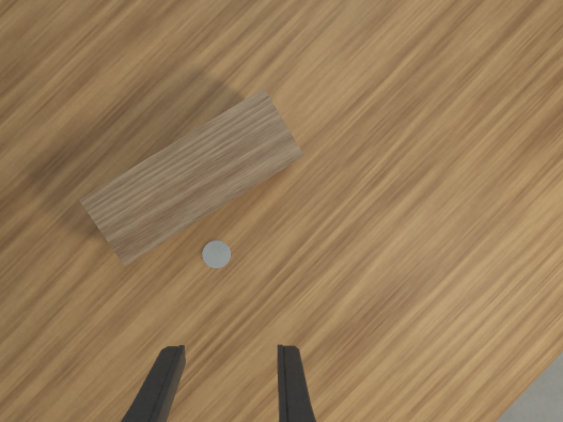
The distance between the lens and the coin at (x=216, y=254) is 11.5 in.
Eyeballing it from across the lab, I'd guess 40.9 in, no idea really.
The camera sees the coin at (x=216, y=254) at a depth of 11.5 in.
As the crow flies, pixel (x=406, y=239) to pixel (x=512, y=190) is 4.1 in.
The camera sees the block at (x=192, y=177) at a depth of 9.3 in.
